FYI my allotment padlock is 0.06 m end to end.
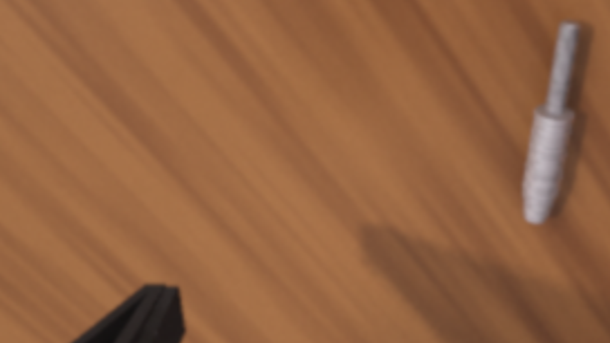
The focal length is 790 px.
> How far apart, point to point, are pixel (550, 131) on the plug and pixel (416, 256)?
0.044 m
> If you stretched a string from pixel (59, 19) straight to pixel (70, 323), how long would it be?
0.076 m
